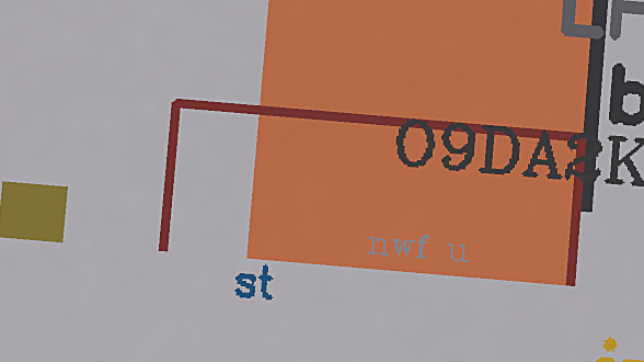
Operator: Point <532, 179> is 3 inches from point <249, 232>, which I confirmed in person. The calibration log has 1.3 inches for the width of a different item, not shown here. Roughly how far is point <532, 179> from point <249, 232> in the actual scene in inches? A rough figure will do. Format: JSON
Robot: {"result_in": 3}
